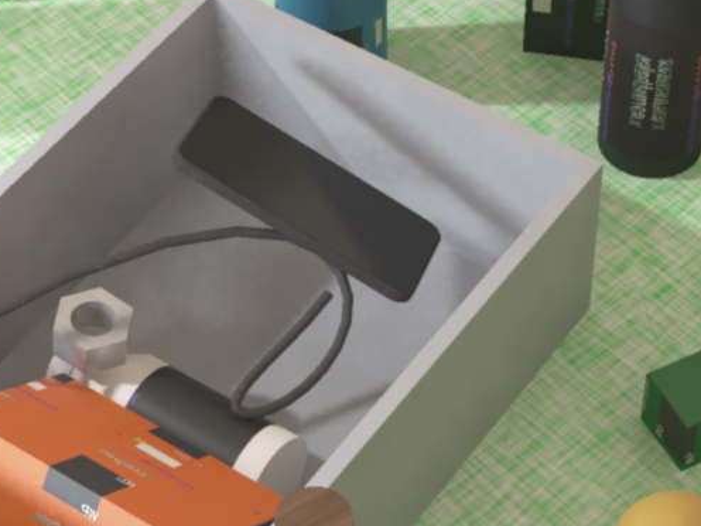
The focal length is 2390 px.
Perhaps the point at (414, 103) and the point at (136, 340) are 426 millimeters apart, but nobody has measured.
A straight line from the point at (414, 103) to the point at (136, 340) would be 205 millimeters long.
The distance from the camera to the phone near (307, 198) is 1279 millimeters.
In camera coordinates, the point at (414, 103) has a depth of 1313 millimeters.
